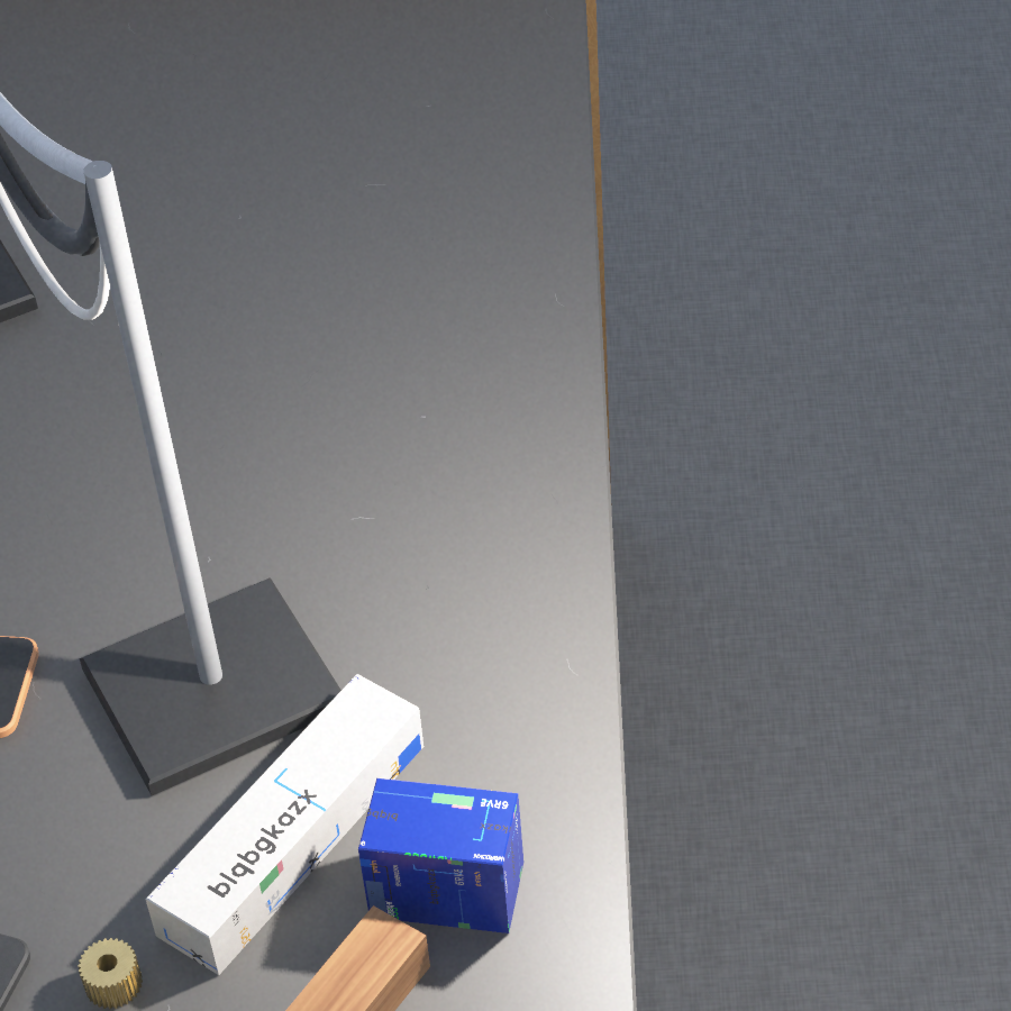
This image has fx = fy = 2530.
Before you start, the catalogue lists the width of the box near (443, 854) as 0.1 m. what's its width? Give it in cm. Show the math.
Physical size ≈ 10.0 cm (given)
No estimate is needed, so the answer is 10.0 cm.
